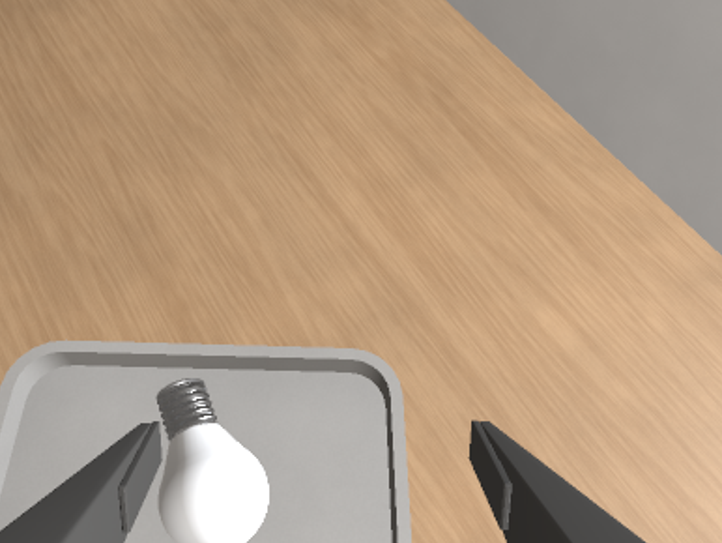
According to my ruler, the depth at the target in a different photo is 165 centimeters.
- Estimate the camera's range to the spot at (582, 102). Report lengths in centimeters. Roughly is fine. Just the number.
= 52
